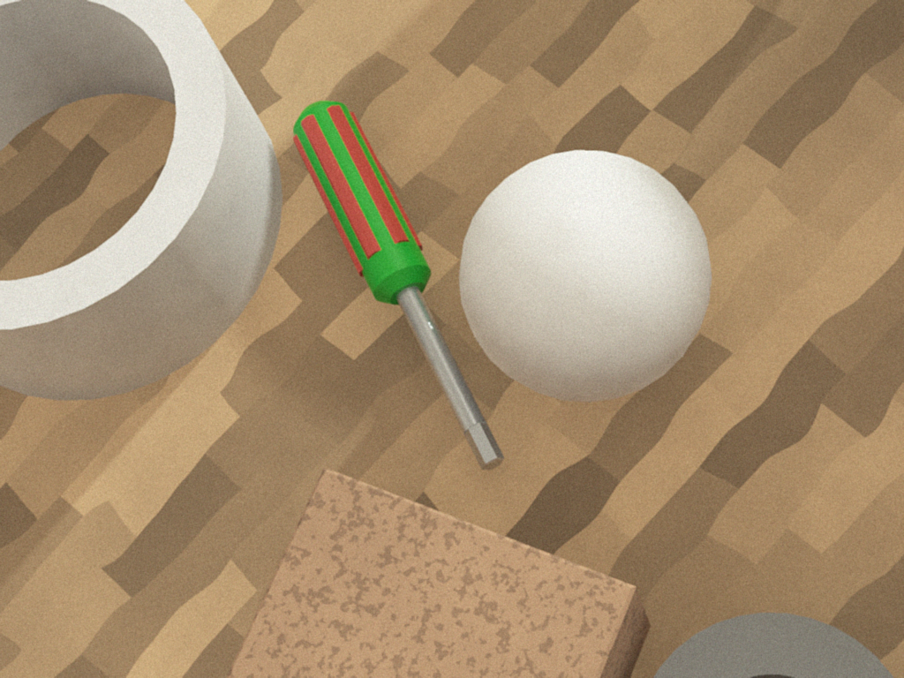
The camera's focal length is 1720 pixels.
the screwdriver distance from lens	41.4 centimeters
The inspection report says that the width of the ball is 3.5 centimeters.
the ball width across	3.5 centimeters
